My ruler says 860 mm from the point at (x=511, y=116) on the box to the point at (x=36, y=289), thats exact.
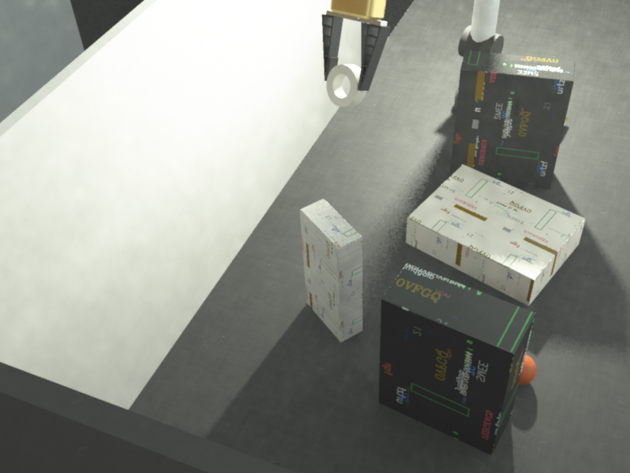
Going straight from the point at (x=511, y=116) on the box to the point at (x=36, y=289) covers 860 mm.
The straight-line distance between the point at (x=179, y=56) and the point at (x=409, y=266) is 762 mm.
